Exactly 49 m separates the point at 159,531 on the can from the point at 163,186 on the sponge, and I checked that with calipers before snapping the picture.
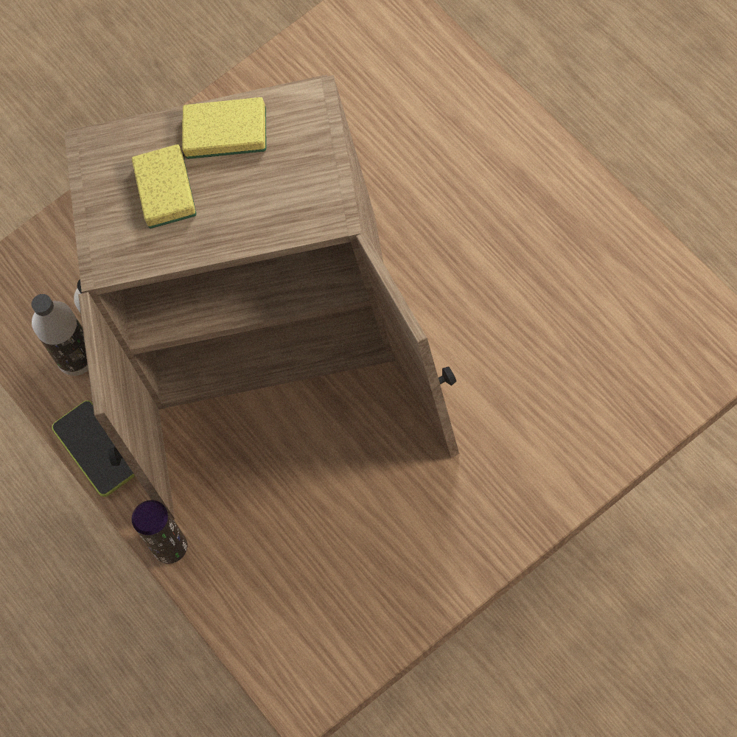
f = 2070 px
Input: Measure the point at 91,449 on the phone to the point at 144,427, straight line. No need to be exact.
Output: 18 cm
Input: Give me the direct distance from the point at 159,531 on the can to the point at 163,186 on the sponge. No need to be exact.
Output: 49 m can't be right. It looks like about 49 cm.
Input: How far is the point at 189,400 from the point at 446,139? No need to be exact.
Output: 58 cm
